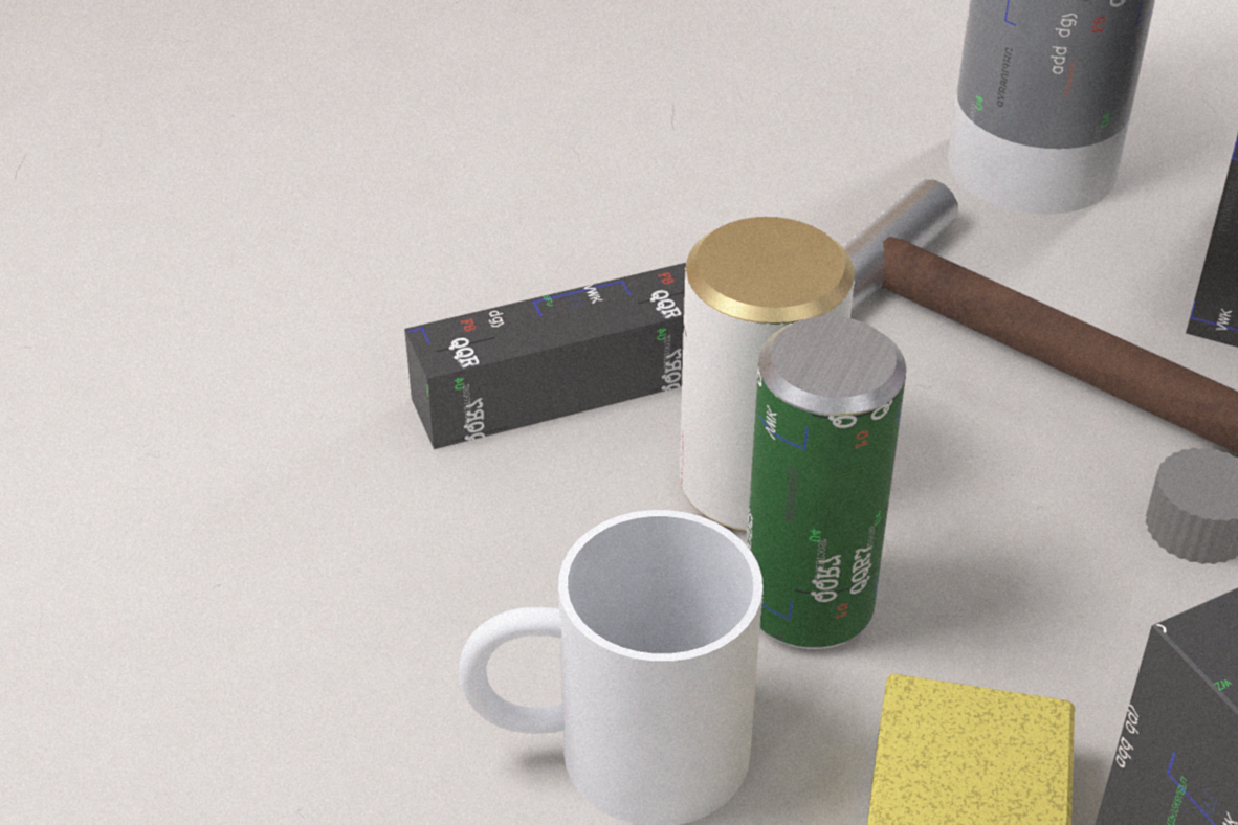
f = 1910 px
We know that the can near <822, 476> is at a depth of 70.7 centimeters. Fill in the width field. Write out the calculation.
Depth ≈ 70.7 cm (from the question)
Opposite edges: (751, 477), (890, 487)
Span in pixels = √((890 - 751)² + (487 - 477)²) = 139 px
True span = depth × span in pixels / focal length = 70.7 × 139 / 1910 = 5.1 cm
